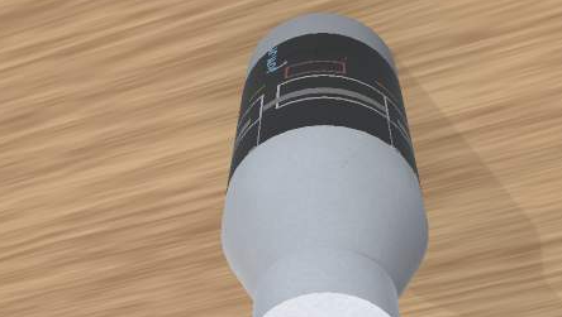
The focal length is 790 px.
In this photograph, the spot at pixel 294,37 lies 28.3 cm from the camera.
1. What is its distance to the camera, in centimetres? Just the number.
28.3
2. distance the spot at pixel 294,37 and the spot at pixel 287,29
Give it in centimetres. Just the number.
1
